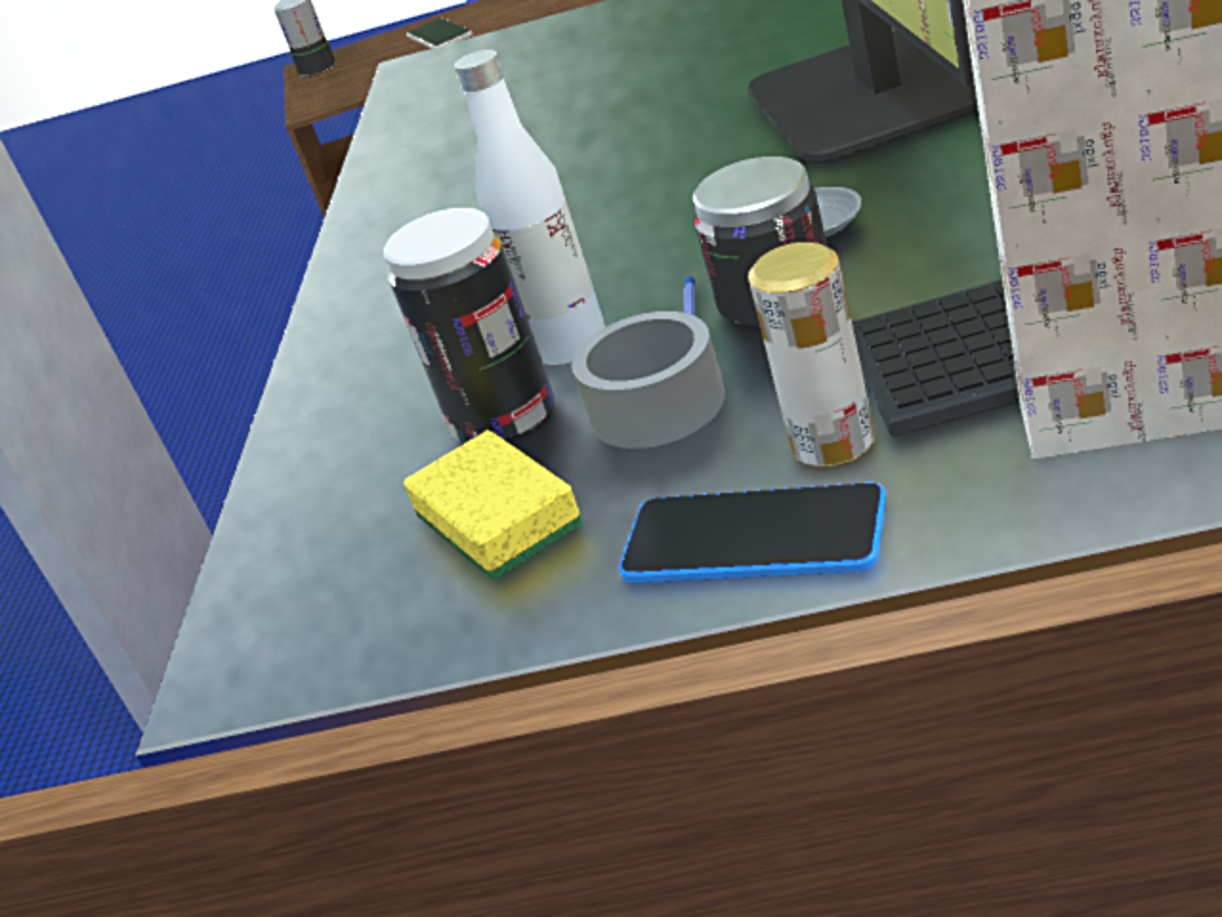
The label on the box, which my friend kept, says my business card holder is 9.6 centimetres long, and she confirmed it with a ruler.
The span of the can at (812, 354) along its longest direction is 13.9 centimetres.
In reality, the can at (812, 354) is 5.1 centimetres wide.
